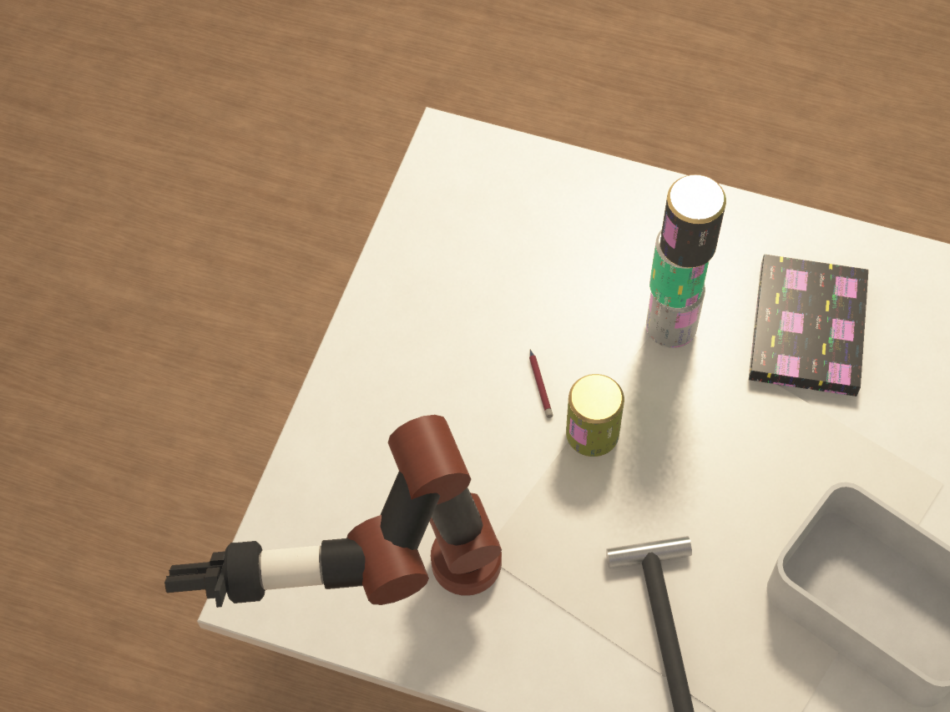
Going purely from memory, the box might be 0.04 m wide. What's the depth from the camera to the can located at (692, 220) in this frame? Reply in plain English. 1.84 m.
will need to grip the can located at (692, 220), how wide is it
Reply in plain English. My estimate is 0.07 m.
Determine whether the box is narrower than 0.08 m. no
